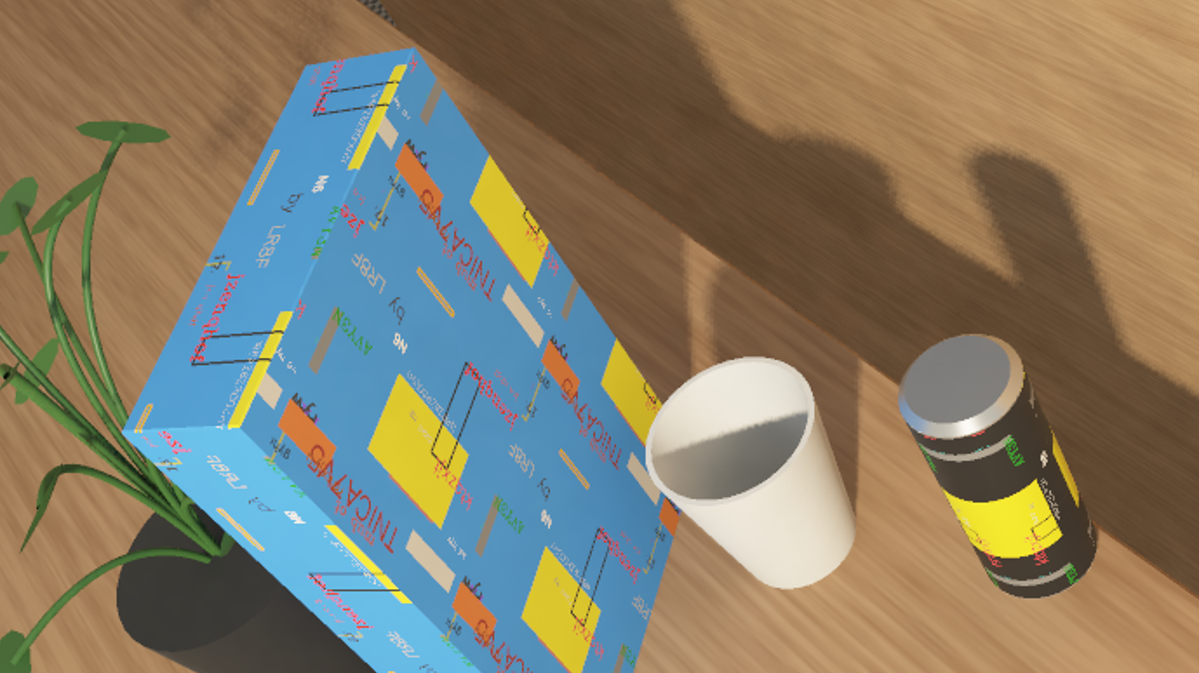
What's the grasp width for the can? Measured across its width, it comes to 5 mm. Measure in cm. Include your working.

5 mm can't be right, so I'll go by the picture.
Distance from the camera ≈ 76.2 cm
Endpoints: (946, 494), (1055, 440)
Apparent span = sqrt((1055 - 946)^2 + (494 - 440)^2) = 122 px
Focal length ≈ 1830 px
Real span = distance from the camera * apparent span / focal length = 76.2 * 122 / 1830 = 5.1 cm
